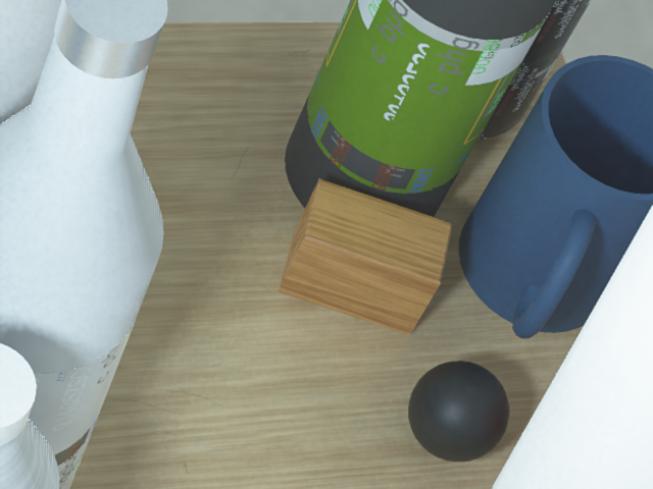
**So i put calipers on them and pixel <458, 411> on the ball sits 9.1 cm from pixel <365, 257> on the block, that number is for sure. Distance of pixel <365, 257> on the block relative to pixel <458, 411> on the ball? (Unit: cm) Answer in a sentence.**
It comes to 9.1 cm.

